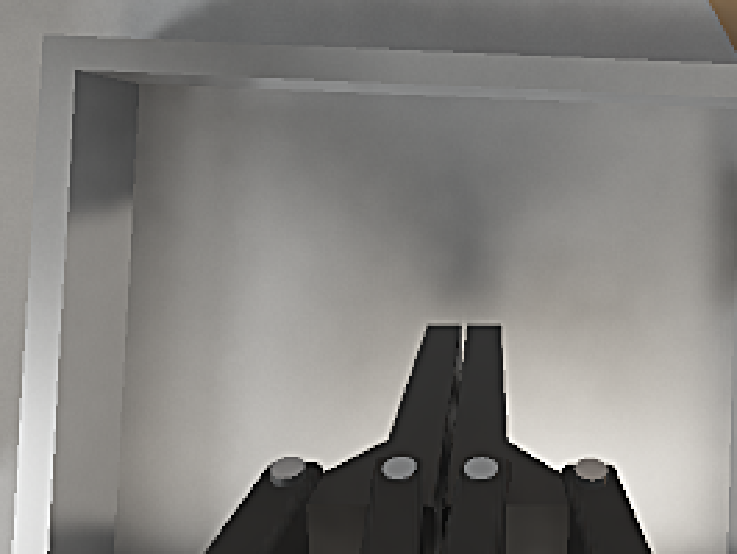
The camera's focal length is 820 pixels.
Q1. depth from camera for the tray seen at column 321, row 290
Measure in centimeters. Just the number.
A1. 18.6

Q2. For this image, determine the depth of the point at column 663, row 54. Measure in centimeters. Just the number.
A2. 16.8

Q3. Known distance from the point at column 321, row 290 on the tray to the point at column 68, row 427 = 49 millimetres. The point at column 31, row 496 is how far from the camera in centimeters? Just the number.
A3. 16.5

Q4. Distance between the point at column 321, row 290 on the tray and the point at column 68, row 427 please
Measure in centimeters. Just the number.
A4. 4.9

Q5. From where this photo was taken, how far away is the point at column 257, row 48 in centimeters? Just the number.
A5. 14.7

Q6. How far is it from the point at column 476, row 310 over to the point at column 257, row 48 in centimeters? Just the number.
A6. 6.7

